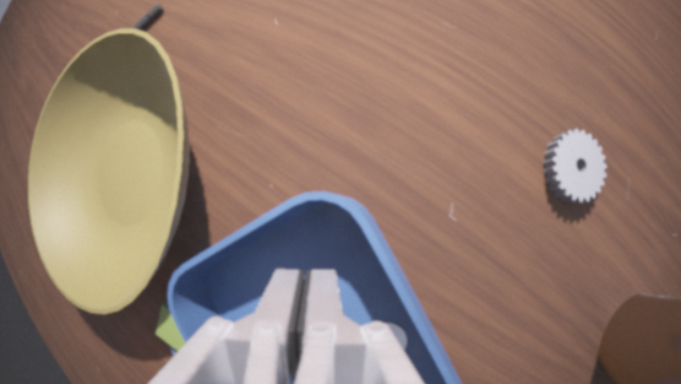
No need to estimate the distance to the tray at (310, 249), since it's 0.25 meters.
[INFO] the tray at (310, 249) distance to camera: 0.25 meters
